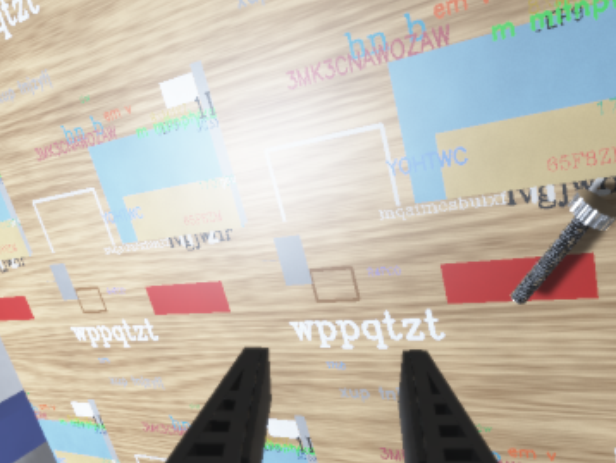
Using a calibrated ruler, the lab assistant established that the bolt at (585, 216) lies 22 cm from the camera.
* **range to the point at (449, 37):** 24.7 cm
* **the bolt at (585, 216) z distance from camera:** 22 cm
